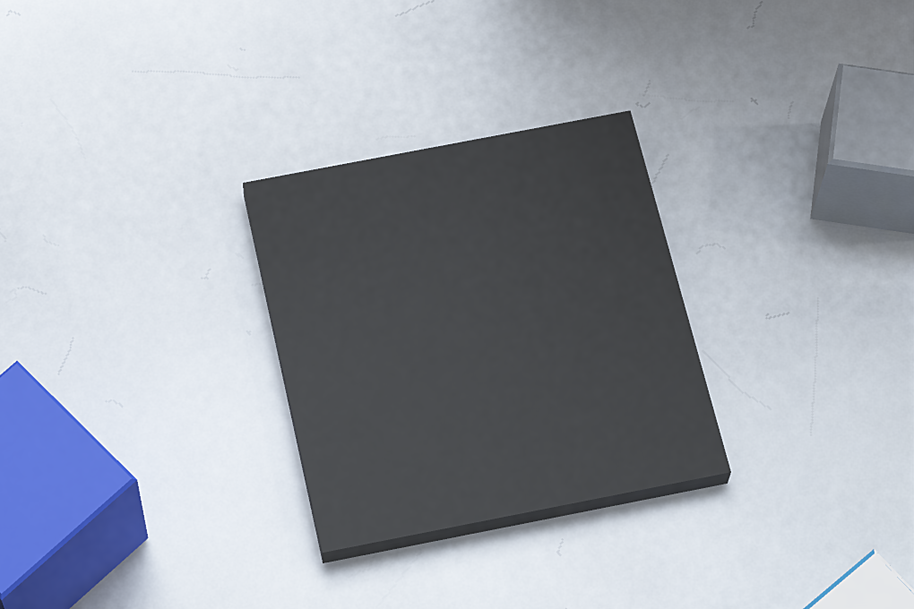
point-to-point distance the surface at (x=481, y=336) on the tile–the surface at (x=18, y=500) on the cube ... 12.5 cm
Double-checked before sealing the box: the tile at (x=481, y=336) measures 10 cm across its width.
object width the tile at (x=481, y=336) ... 10 cm
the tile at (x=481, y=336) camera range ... 72.8 cm
